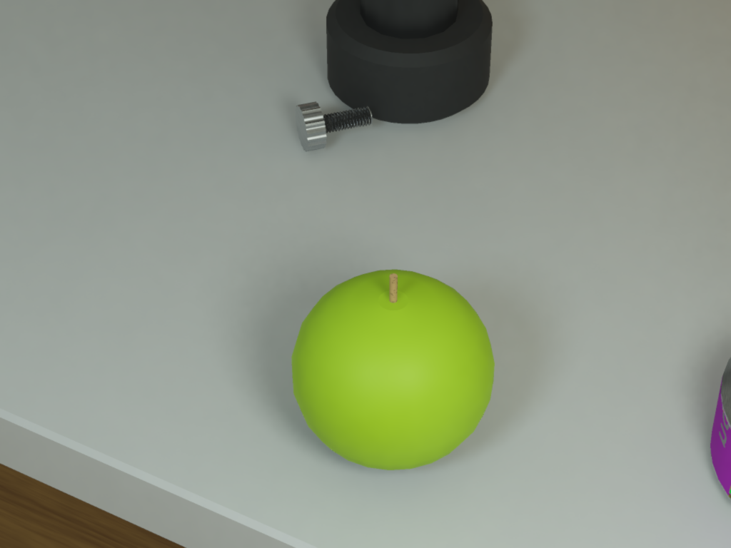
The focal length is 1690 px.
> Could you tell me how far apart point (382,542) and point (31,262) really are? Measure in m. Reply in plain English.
It comes to 0.189 meters.
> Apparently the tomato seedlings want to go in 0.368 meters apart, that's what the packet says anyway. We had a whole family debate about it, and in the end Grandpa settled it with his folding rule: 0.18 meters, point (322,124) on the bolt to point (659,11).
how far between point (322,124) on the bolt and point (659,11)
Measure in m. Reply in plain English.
0.18 meters
